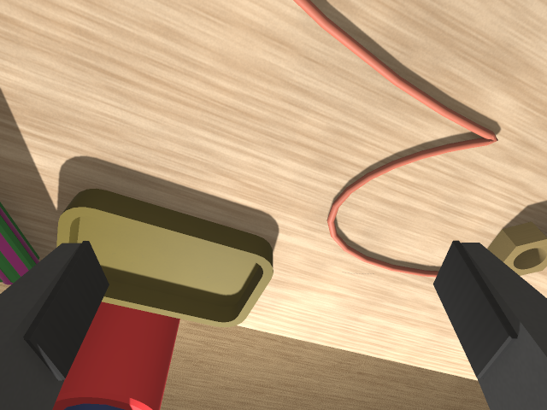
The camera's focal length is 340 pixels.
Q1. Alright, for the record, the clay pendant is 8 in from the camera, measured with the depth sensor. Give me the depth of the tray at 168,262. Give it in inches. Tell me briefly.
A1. 7.5 in, roughly.

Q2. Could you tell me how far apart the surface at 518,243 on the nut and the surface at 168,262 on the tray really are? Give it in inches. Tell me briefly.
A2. About 7.3 in.

